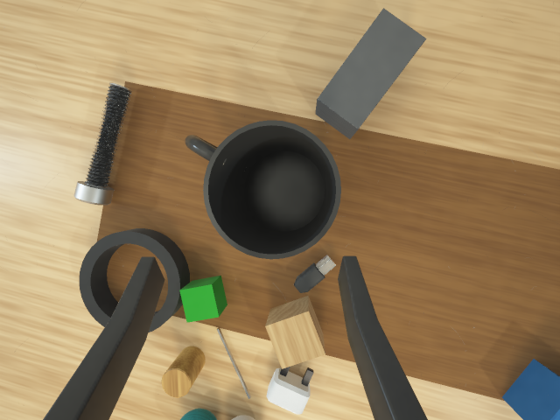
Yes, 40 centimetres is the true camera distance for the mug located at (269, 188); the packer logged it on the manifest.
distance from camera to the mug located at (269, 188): 40 centimetres
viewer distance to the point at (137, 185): 42 centimetres
